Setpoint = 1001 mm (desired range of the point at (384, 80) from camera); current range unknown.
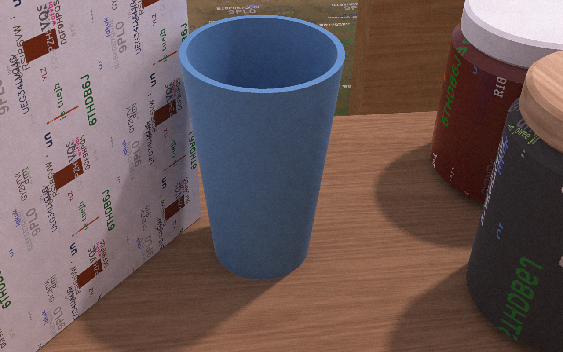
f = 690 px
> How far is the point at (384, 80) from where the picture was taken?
approximately 1250 mm
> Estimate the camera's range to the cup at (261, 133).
approximately 268 mm
